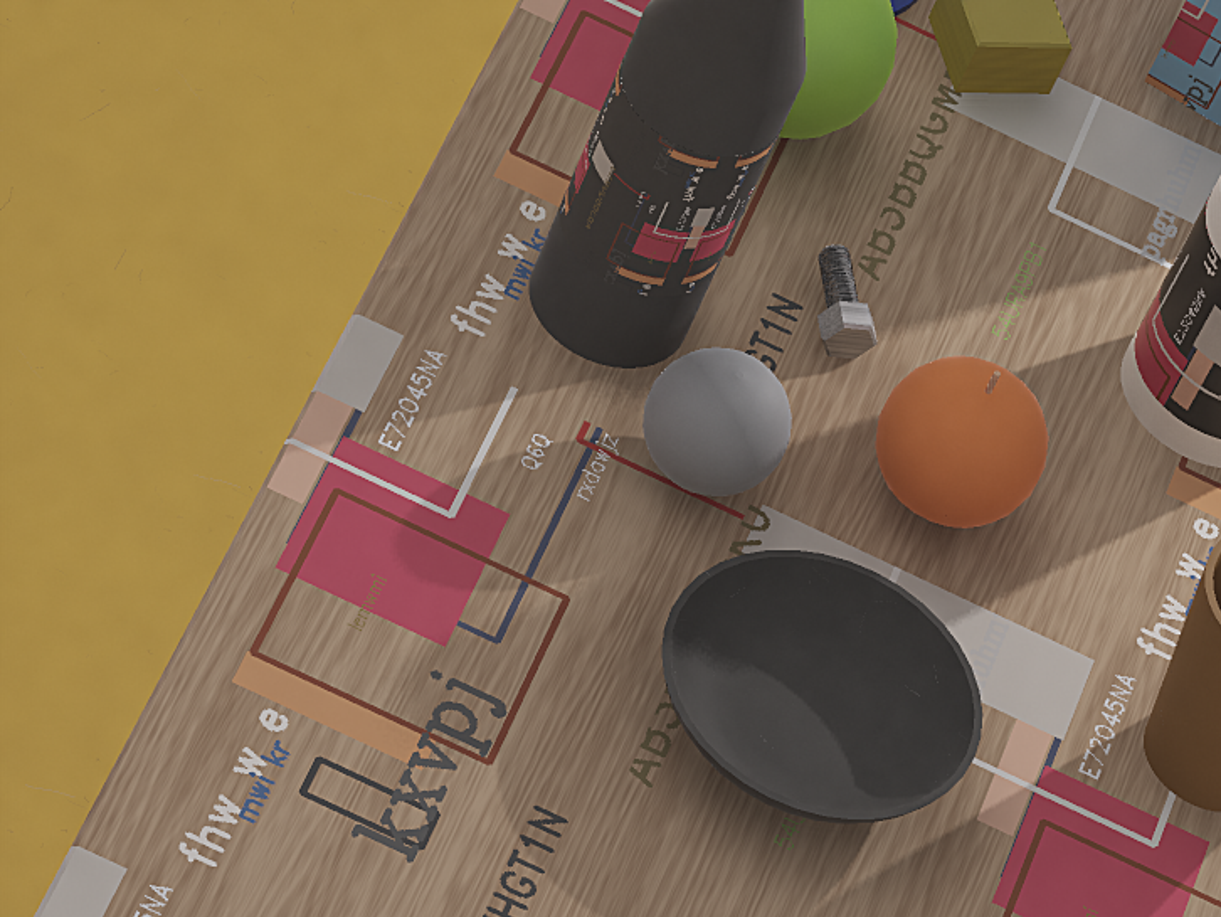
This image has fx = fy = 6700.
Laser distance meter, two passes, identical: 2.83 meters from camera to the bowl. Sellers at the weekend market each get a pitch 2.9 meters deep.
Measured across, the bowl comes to 0.14 meters.
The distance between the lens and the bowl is 2.83 meters.
